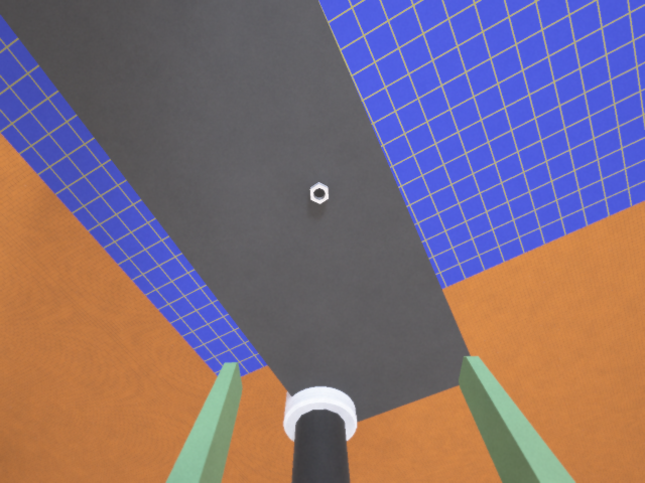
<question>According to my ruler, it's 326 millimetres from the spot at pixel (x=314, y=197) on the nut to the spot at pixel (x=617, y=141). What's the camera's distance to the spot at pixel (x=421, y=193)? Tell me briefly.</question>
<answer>The depth is 369 millimetres.</answer>
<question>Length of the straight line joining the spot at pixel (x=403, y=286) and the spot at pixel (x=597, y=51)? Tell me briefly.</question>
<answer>Straight line: 305 millimetres.</answer>
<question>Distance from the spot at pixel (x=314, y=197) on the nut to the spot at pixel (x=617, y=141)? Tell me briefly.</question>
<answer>That's given as 326 millimetres.</answer>
